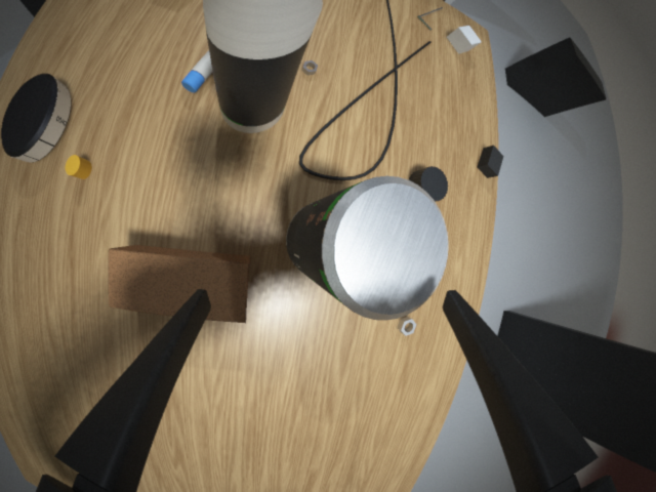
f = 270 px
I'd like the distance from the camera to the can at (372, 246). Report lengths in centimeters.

11.1 cm

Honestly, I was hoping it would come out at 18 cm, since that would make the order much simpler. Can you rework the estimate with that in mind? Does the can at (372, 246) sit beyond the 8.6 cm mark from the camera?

yes

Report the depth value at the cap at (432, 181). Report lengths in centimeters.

23.4 cm

